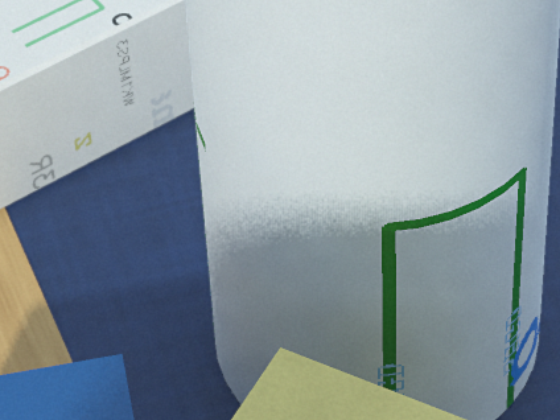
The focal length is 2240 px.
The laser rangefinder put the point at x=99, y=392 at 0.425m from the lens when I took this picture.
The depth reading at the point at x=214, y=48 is 0.396m.
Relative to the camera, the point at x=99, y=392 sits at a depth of 0.425m.
